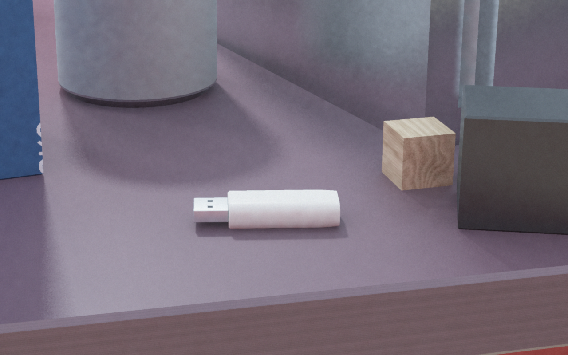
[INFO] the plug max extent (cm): 5
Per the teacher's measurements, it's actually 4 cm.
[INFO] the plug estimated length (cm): 4
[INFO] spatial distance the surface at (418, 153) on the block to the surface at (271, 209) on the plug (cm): 5
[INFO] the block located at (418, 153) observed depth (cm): 38
